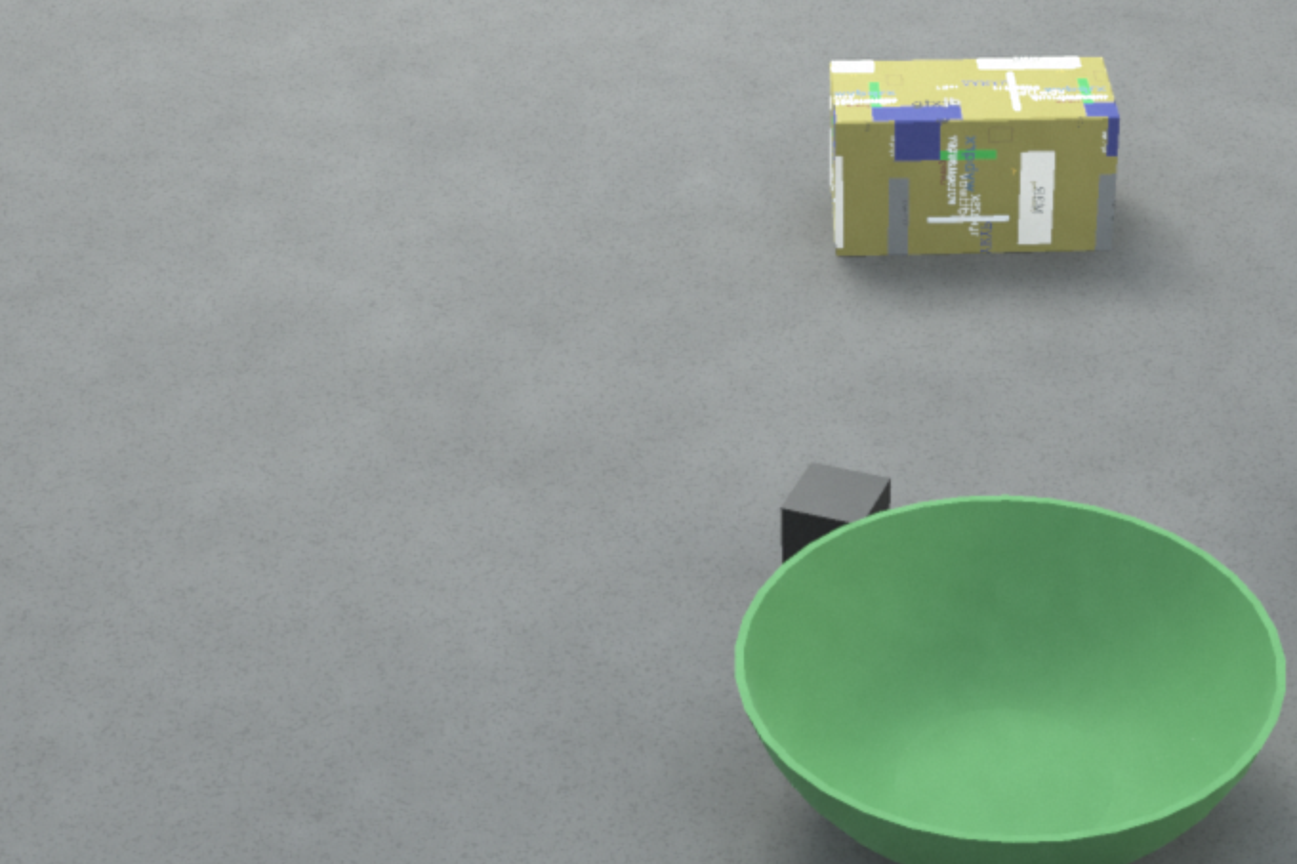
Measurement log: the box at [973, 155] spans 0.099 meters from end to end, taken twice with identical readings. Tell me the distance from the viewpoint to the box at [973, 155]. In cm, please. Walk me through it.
True size = 9.9 cm (as stated)
Edge pixels: (832, 159), (1116, 154)
Apparent size = sqrt((1116 - 832)^2 + (159 - 154)^2) = 284 px
Focal length ≈ 2510 px
Depth = focal length * true size / apparent size = 2510 * 9.9 / 284 = 87.5 cm
